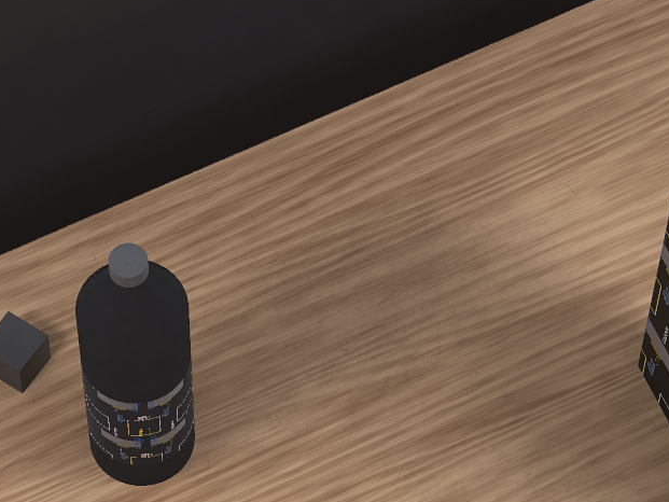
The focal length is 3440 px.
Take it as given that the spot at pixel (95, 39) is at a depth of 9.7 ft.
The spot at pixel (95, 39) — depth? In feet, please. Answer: 9.7 ft.
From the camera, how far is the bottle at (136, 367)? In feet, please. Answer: 8.7 ft.
